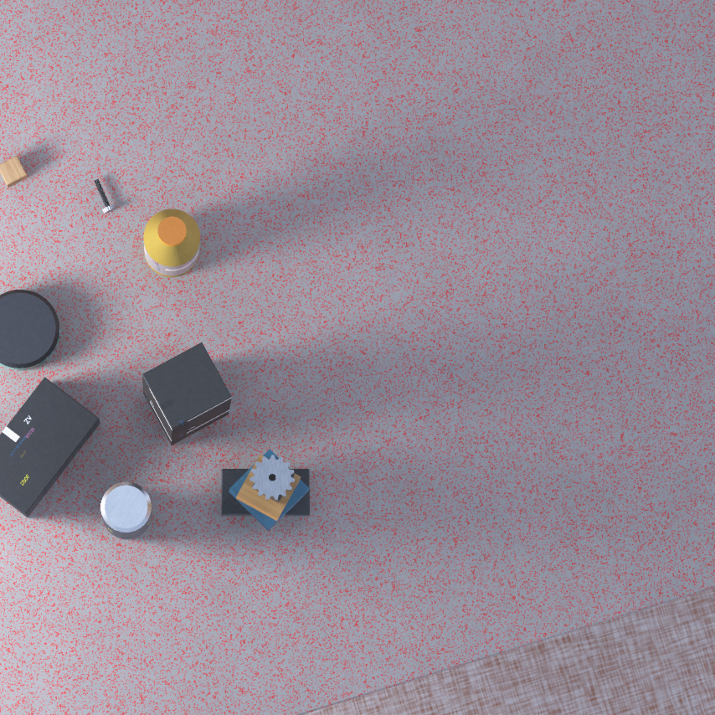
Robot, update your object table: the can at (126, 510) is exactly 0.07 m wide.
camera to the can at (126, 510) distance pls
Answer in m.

5.57 m

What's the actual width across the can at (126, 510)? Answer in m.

0.07 m

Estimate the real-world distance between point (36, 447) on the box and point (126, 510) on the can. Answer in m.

0.19 m

